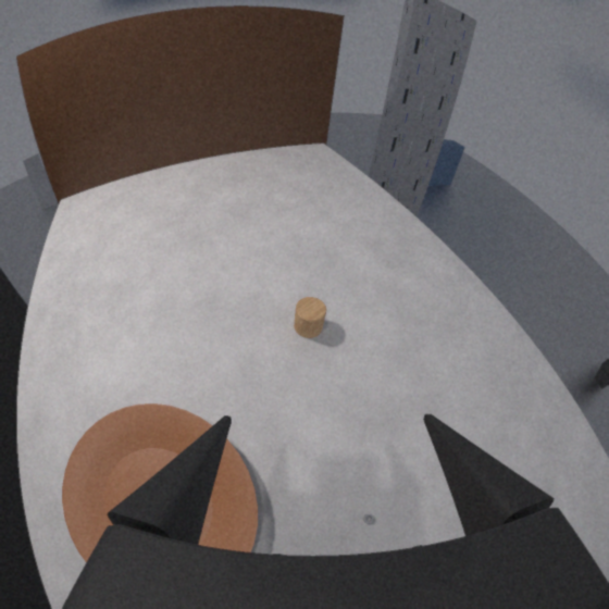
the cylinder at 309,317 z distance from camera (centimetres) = 35.7
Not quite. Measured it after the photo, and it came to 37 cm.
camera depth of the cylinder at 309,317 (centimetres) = 37
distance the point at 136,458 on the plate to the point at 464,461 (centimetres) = 32.5
